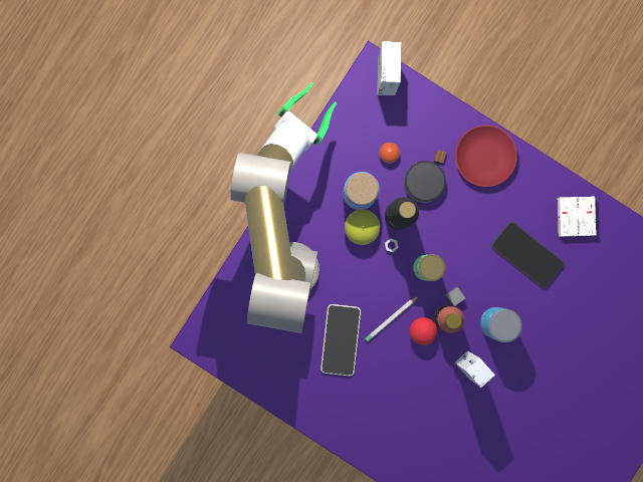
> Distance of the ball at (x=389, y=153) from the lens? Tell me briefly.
The ball at (x=389, y=153) sits about 7.4 feet away.
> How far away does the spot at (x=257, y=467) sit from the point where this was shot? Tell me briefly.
Roughly 9.8 feet.
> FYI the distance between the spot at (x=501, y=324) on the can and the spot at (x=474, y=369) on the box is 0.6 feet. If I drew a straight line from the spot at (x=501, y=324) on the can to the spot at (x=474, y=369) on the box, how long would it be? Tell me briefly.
Based on your figure, 0.6 feet.
